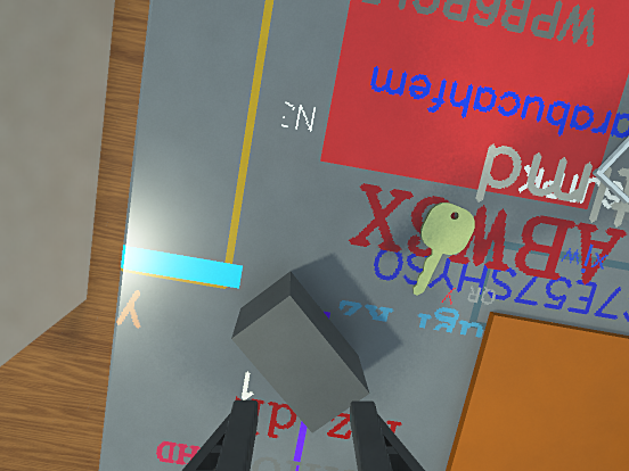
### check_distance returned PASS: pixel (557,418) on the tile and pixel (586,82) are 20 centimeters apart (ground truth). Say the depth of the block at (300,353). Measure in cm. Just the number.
25.5

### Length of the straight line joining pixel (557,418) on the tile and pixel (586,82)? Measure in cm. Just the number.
20

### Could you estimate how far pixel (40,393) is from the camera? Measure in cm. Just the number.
111.7

